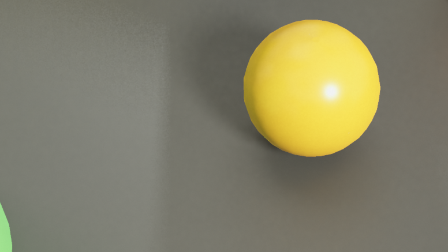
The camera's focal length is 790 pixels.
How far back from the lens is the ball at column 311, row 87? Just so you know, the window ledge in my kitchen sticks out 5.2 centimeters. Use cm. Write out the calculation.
Real size ≈ 4.1 cm
Edge pixels: (251, 118), (372, 57)
Size in the image = √((372 − 251)² + (118 − 57)²) = 136 px
Distance = focal length × real size ÷ size in the image = 790 × 4.1 ÷ 136 = 23.8 cm
